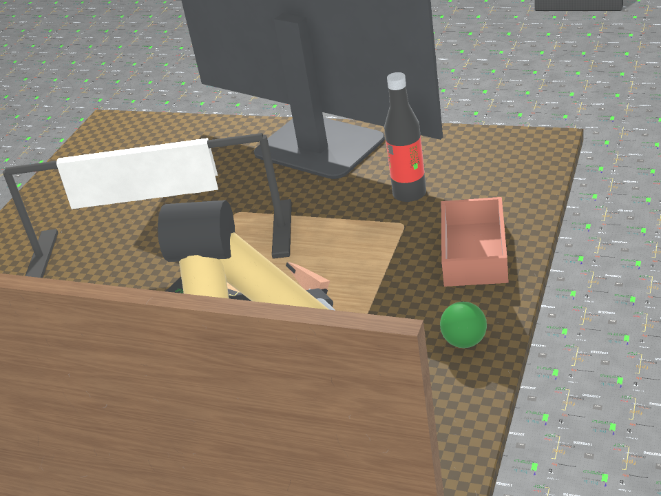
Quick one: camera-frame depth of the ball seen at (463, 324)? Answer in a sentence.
The camera sees the ball seen at (463, 324) at a depth of 1.45m.
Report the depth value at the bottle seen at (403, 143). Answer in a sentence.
The bottle seen at (403, 143) has a depth from the camera of 1.73m.
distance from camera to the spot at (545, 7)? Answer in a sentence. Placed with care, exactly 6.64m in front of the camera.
Seen from the camera, the spot at (545, 7) lies at a depth of 6.64m.
